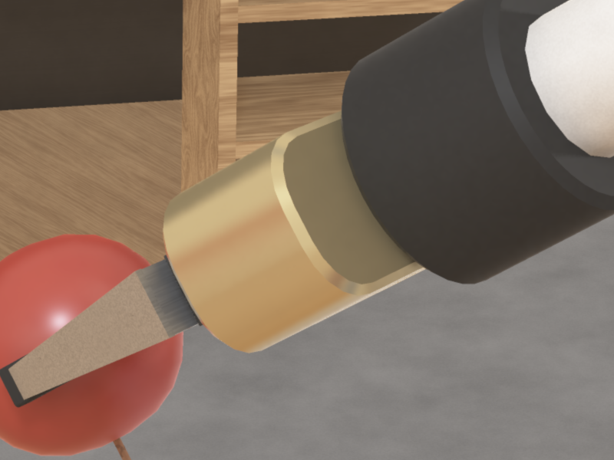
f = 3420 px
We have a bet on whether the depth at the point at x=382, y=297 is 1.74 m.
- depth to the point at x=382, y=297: 1.68 m.
